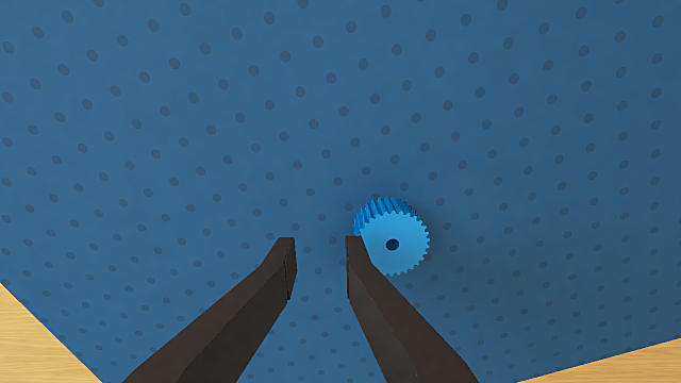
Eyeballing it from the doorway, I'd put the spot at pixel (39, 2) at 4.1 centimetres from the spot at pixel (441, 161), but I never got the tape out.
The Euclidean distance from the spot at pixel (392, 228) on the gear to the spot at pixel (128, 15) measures 15.6 centimetres.
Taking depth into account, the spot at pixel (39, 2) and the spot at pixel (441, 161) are 20 centimetres apart.
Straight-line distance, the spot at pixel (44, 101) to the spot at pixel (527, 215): 26.4 centimetres.
